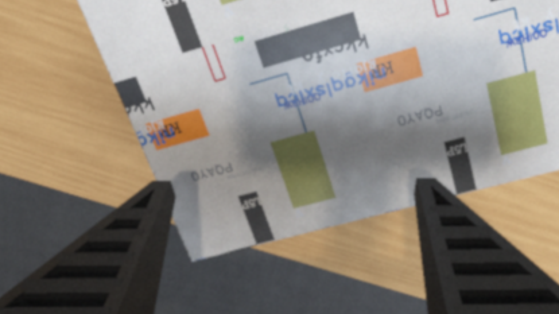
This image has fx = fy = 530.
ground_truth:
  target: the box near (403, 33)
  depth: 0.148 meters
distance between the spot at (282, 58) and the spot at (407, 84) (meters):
0.038
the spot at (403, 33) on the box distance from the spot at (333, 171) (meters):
0.049
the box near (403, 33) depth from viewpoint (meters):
0.148
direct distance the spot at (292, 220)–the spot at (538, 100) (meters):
0.086
